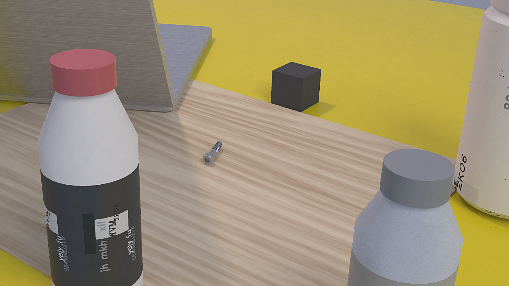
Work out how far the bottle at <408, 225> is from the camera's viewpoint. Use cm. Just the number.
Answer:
29.1
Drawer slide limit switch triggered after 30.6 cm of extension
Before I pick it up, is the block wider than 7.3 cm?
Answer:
no
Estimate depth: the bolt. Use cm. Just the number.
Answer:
52.9
